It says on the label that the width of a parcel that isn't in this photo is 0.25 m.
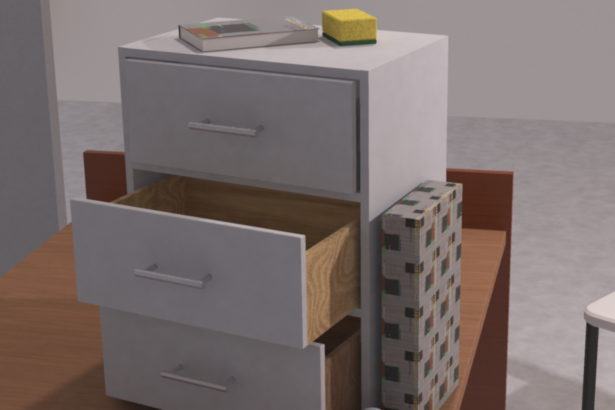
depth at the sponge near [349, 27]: 1.8 m.
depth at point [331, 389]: 1.8 m.
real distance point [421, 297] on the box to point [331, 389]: 0.2 m.
